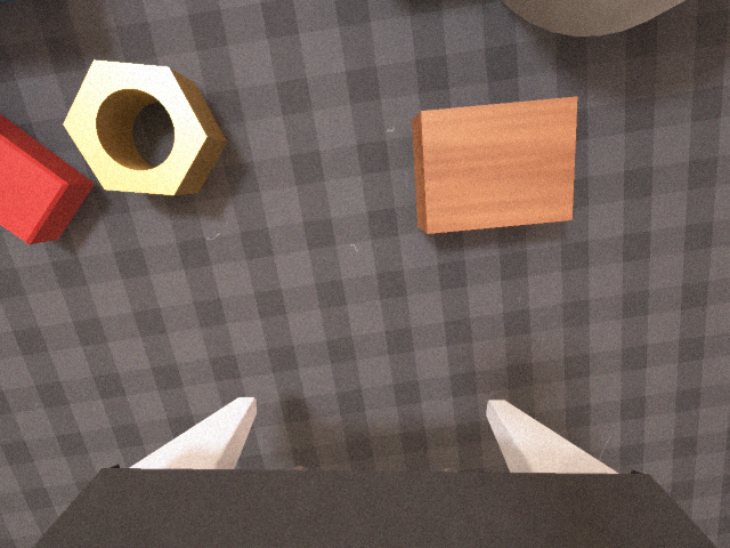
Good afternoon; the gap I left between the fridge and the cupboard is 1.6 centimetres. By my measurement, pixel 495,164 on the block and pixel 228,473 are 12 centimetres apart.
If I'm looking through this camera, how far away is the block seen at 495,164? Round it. roughly 13 centimetres
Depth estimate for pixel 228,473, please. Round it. roughly 8 centimetres
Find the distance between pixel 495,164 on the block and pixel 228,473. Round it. 12 centimetres
